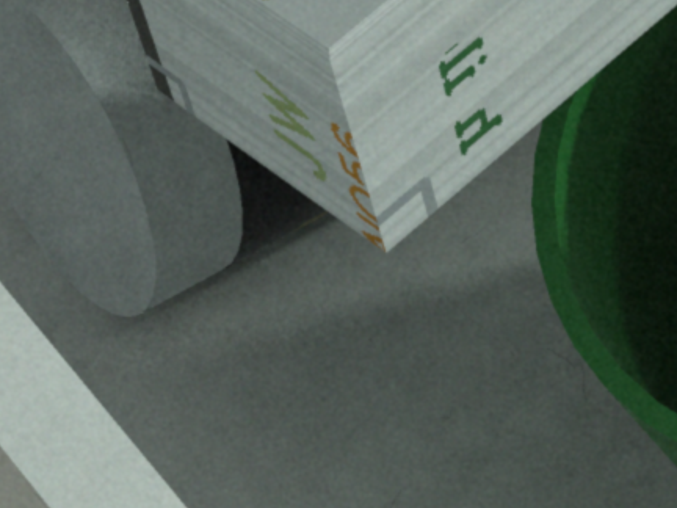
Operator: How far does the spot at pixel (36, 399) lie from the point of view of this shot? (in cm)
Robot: 38 cm
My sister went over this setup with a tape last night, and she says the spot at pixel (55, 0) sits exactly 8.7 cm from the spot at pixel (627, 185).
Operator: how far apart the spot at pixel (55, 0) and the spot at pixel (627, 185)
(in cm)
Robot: 8.7 cm
